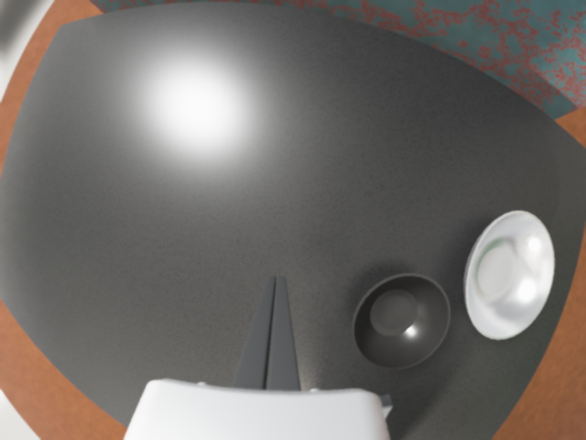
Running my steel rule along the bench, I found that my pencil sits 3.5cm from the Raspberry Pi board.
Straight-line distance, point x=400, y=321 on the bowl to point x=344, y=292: 8.3cm.
